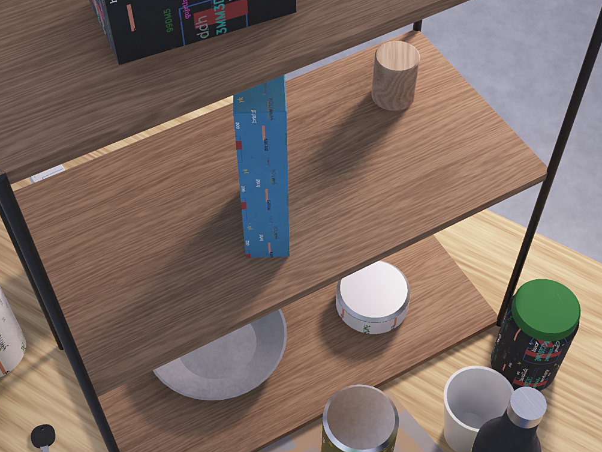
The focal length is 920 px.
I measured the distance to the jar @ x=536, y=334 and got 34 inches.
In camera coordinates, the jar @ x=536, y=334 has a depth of 34 inches.
